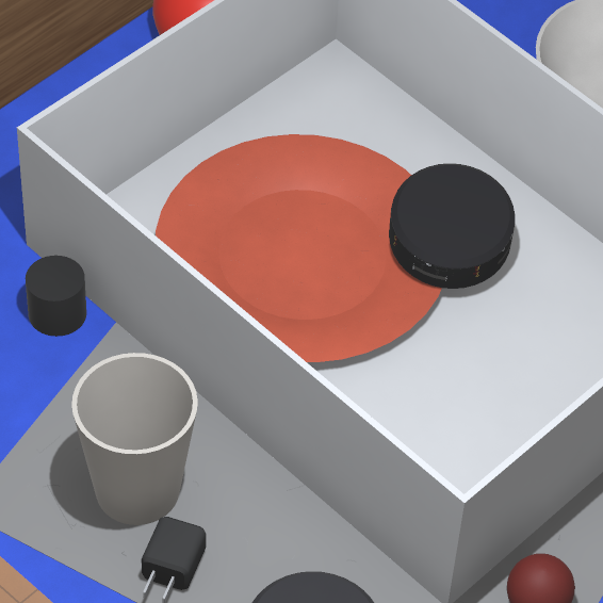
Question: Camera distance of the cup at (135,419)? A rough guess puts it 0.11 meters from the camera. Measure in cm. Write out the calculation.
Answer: Physical size: about 11.0 cm
Edges: (121, 355), (166, 515)
Size in the image = sqrt((166 - 121)^2 + (515 - 355)^2) = 166 px
Focal length: about 2400 px
Depth = focal length * physical size / size in the image = 2400 * 11.0 / 166 = 159.0 cm
